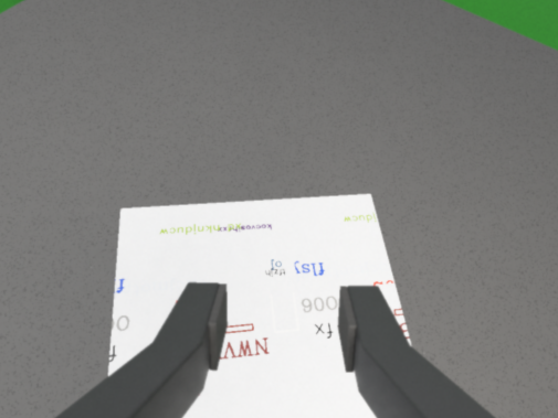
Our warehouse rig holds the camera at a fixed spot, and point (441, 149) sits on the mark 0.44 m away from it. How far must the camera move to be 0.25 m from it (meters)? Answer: 0.19 m.
